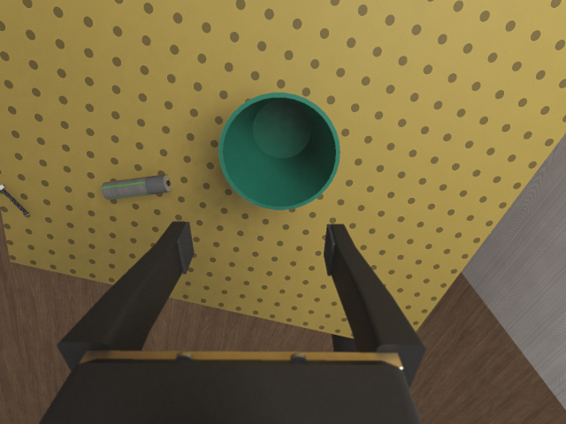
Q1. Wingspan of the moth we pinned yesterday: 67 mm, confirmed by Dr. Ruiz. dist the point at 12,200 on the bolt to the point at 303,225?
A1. About 313 mm.

